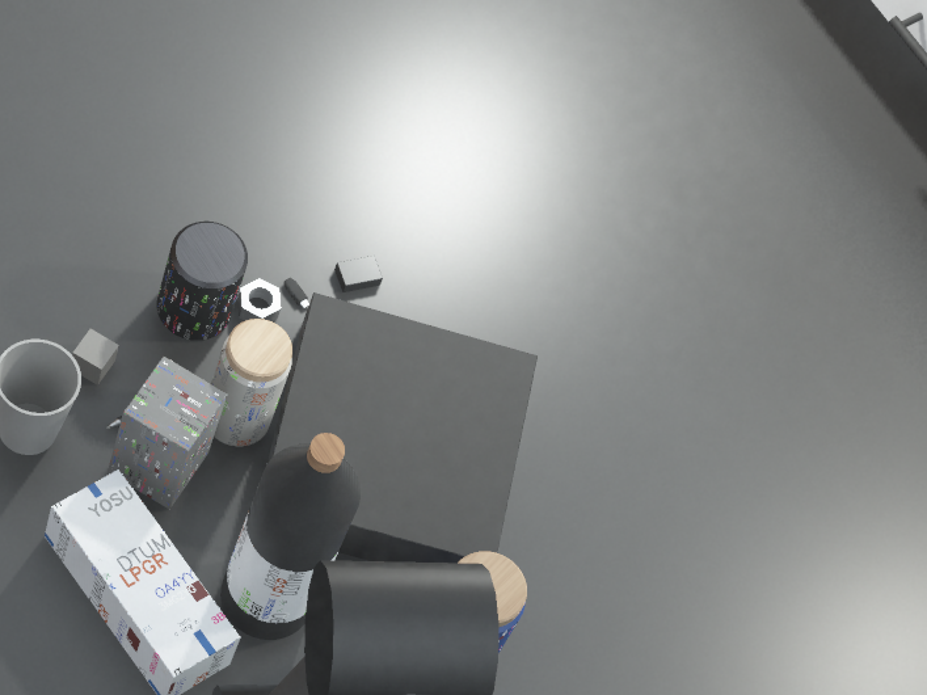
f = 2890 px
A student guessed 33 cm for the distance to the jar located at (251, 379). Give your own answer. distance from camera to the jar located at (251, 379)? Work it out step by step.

Physical span: about 6.3 cm
Edges: (216, 371), (280, 393)
Span in the image = sqrt((280 - 216)^2 + (393 - 371)^2) = 68 px
Depth = focal length * physical span / span in the image = 2890 * 6.3 / 68 = 267.8 cm
